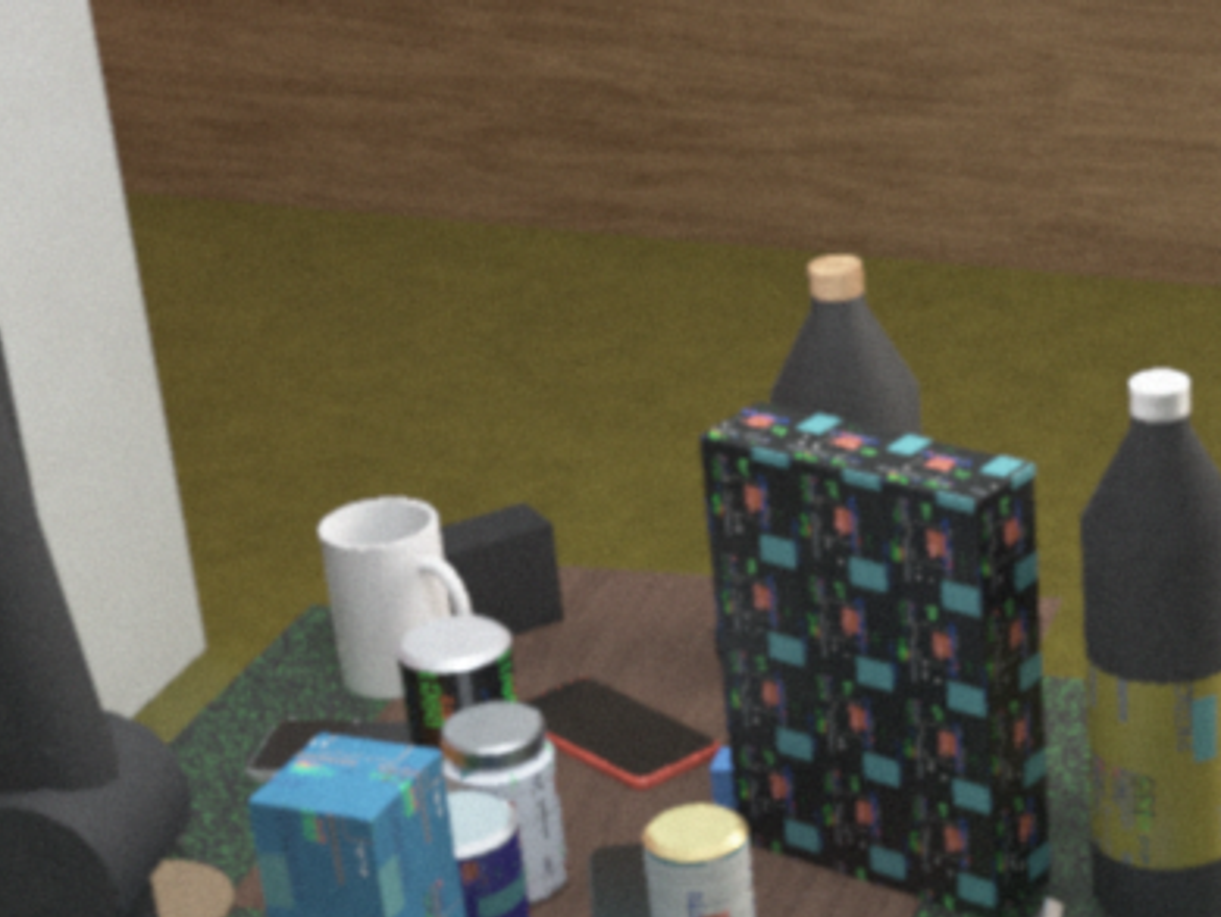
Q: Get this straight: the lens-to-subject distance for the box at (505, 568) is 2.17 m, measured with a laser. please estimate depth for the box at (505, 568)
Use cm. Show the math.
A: Distance = 217.0 cm (as stated)
So the depth is 217.0 cm.
